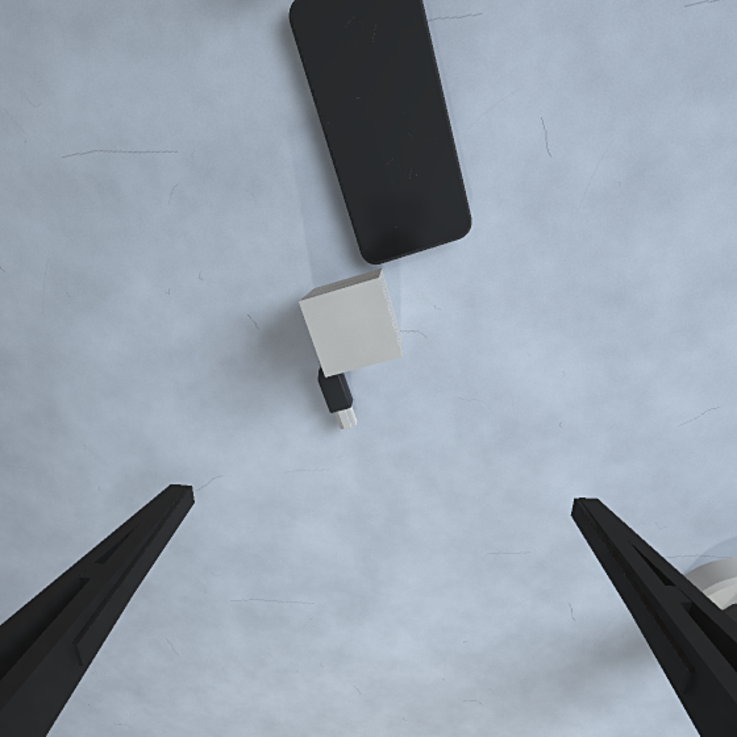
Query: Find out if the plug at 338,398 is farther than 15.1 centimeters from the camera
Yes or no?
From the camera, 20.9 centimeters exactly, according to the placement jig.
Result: yes
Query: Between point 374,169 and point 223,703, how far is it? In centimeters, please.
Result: 35.8 centimeters
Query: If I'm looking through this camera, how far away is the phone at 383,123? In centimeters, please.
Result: 17.3 centimeters
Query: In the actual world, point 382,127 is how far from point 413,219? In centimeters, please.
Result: 3.8 centimeters
